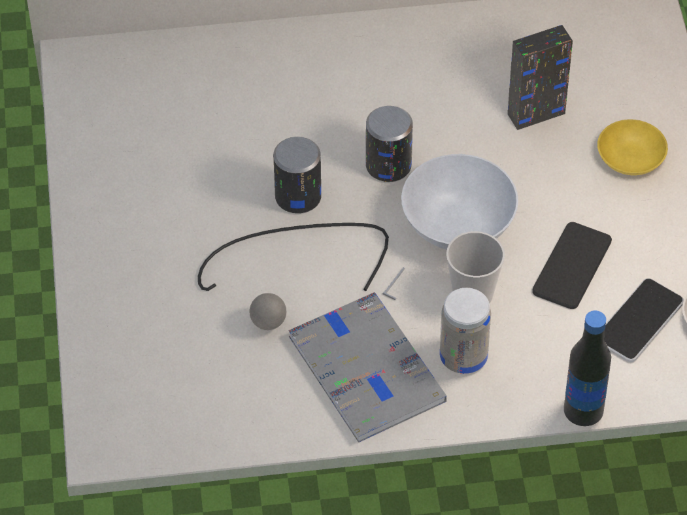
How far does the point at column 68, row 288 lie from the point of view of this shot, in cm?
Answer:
about 378 cm
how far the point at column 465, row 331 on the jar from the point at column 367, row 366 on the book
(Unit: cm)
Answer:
about 17 cm
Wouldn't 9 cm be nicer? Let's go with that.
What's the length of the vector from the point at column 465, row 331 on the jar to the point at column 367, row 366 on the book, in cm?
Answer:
about 17 cm
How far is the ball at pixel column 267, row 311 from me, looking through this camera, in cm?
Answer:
about 369 cm
